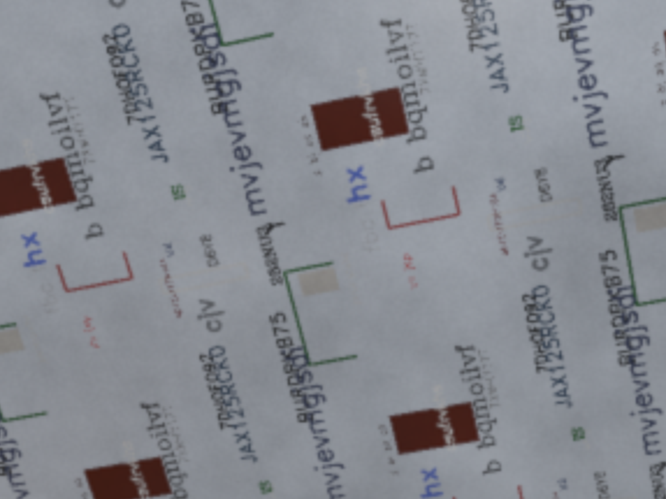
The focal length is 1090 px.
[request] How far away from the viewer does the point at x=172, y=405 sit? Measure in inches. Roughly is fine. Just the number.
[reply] 12
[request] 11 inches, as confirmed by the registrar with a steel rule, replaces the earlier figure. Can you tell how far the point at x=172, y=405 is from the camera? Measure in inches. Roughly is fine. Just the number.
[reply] 11
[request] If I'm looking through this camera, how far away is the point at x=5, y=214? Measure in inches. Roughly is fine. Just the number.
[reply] 11
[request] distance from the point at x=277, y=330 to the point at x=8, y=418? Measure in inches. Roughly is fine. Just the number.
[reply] 3
